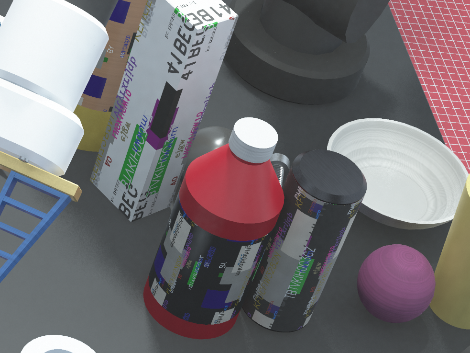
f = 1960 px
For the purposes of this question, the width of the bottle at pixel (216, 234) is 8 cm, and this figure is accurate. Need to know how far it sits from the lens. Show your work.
Actual size ≈ 8.0 cm (as stated)
Endpoints: (172, 209), (266, 244)
Size in the image = √((266 − 172)² + (244 − 209)²) = 100 px
Distance = focal length × actual size / size in the image = 1960 × 8.0 / 100 = 156.8 cm
